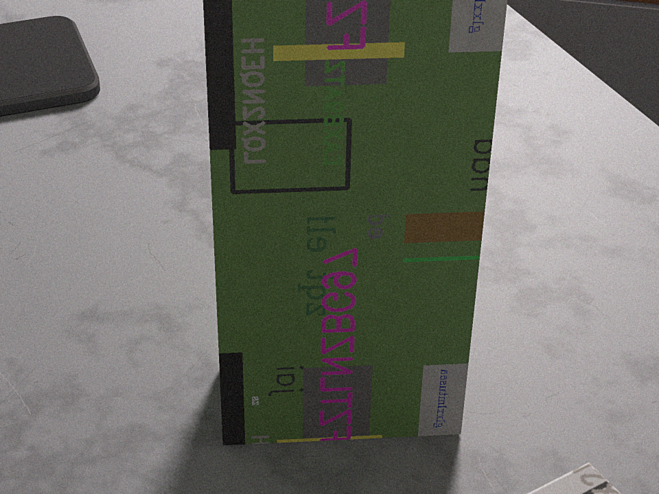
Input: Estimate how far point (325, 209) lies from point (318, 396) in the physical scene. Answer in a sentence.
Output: The straight-line distance between point (318, 396) and point (325, 209) is 7.8 cm.
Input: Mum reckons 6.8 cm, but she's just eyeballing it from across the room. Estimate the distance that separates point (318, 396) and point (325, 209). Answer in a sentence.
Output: As the crow flies, point (318, 396) to point (325, 209) is 7.8 cm.
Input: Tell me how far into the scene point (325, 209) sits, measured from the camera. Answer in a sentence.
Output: In camera coordinates, point (325, 209) has a depth of 42 cm.
